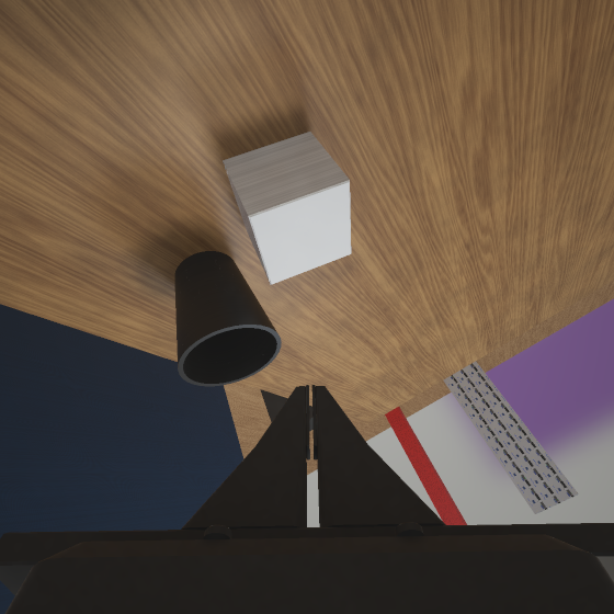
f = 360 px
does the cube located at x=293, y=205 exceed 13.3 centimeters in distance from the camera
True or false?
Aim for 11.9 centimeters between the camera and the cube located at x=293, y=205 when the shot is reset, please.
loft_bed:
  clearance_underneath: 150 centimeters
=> true
